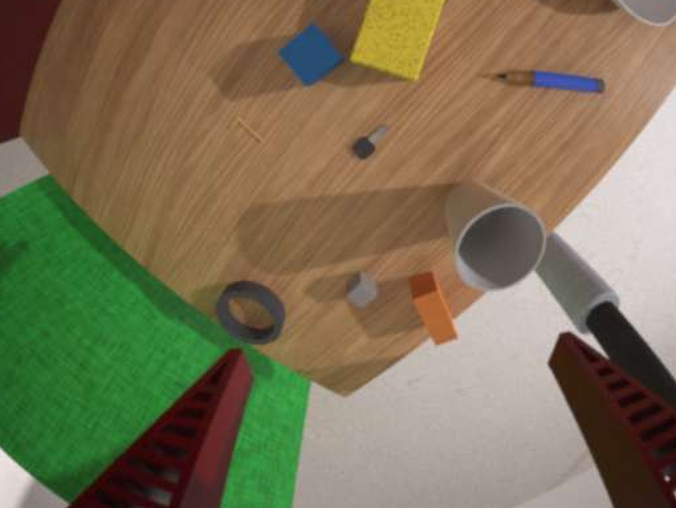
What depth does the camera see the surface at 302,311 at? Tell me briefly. Somewhere near 45.2 cm.
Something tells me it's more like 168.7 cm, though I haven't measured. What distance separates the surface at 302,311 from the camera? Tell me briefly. Roughly 45.2 cm.
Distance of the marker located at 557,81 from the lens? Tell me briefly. 25.3 cm.
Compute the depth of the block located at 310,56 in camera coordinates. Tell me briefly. 25.4 cm from the camera.
